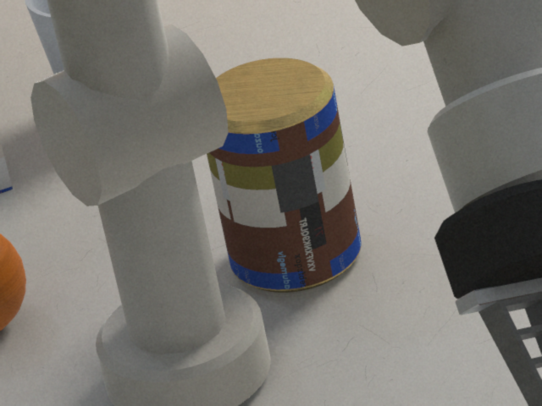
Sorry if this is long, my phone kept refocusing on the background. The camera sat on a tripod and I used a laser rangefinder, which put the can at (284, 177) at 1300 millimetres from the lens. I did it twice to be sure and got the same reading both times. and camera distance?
1300 millimetres
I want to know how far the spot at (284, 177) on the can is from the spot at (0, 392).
189 millimetres
